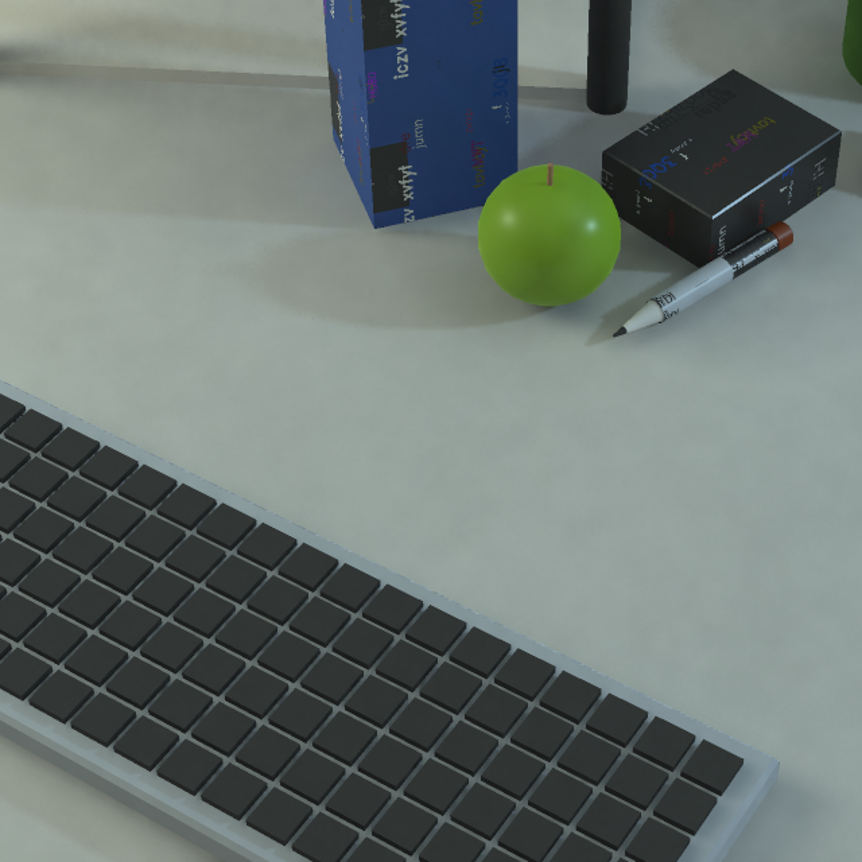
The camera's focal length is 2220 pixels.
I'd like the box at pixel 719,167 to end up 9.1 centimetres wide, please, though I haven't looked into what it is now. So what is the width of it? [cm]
Looks like 9.5 centimetres.
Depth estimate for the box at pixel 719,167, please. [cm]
It's roughly 96.7 centimetres from the lens.
